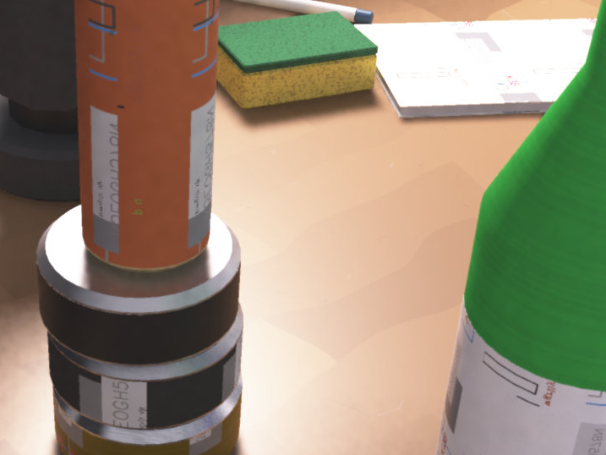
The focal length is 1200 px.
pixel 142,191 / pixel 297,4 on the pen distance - 54.1 centimetres
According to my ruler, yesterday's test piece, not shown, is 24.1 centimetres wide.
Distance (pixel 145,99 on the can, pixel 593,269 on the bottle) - 17.2 centimetres
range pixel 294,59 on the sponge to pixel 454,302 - 24.1 centimetres
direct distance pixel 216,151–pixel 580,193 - 44.7 centimetres
